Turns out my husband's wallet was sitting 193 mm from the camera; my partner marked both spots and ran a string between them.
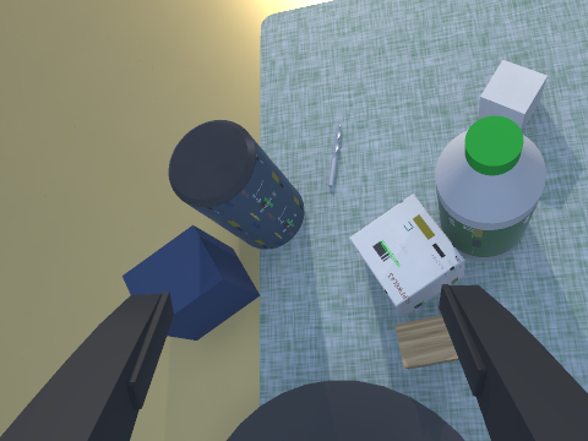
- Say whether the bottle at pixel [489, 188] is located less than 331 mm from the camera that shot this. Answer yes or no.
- Yes.
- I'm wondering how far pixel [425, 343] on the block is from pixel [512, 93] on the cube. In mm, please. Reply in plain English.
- About 206 mm, straight-line.
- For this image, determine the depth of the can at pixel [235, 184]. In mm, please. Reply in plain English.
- Approximately 329 mm.
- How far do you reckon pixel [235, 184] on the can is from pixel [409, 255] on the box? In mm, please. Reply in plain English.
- Approximately 130 mm.
